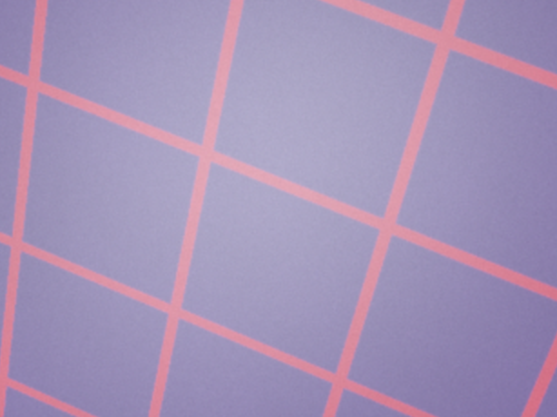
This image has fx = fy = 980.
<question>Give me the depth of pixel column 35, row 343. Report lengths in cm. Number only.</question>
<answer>23</answer>
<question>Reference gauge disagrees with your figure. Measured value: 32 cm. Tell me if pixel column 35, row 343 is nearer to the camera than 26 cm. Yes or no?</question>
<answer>No.</answer>
